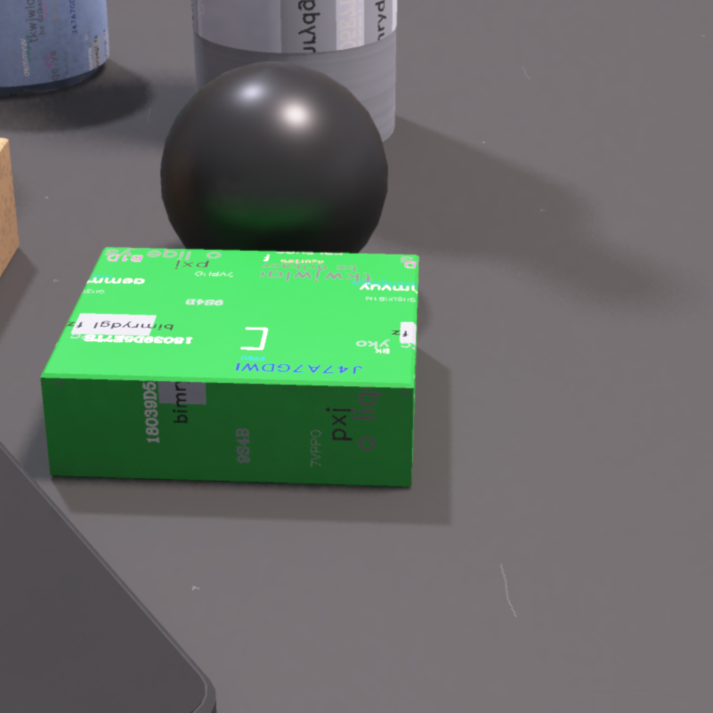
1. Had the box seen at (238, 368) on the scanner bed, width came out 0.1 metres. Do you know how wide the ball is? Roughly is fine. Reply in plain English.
In reality, the ball is 0.07 metres wide.
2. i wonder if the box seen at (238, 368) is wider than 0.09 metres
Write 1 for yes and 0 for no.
1
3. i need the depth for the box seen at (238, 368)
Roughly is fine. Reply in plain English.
Relative to the camera, the box seen at (238, 368) sits at a depth of 0.41 metres.
